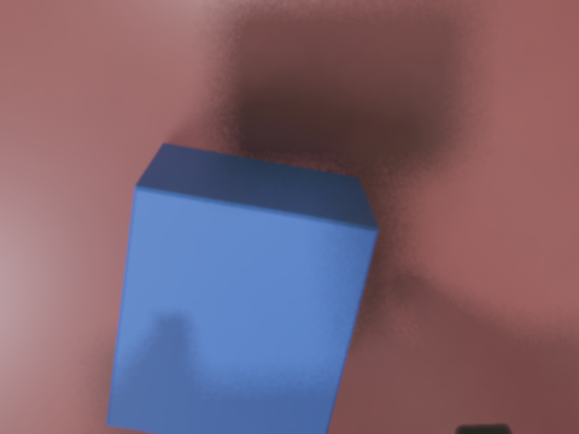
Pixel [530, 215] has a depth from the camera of 8.7 inches.
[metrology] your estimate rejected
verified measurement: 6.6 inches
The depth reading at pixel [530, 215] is 6.6 inches.
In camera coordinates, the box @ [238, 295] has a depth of 5.3 inches.
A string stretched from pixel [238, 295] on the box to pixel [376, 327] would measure 2.2 inches.
